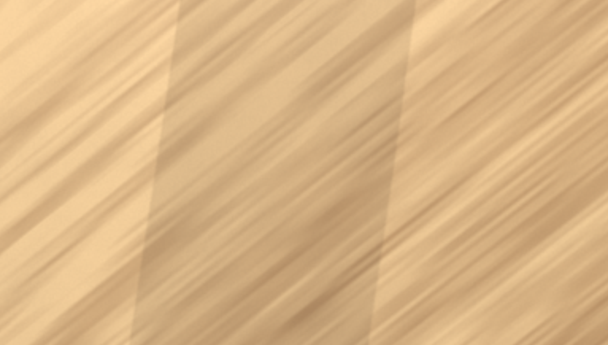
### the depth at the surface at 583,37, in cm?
21.2 cm

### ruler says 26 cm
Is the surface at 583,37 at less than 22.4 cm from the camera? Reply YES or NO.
NO

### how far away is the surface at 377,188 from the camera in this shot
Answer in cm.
24.7 cm

